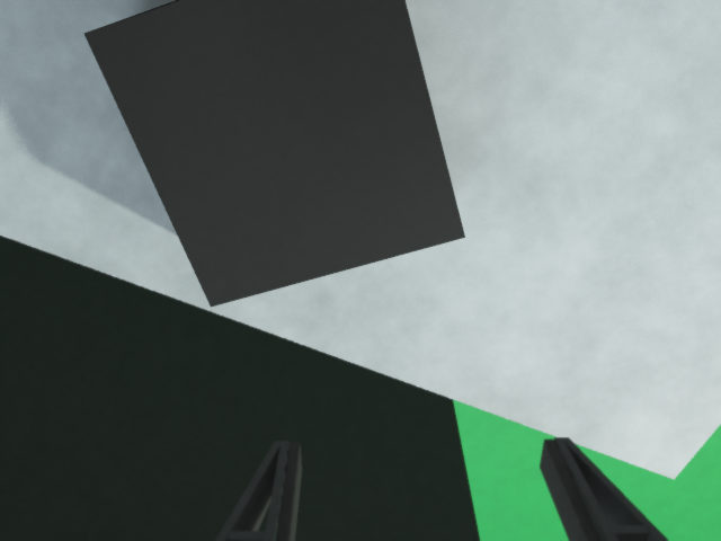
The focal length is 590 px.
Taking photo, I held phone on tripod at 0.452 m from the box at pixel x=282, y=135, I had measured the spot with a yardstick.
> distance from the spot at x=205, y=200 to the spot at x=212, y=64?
about 0.105 m
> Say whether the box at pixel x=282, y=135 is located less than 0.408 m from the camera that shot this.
no
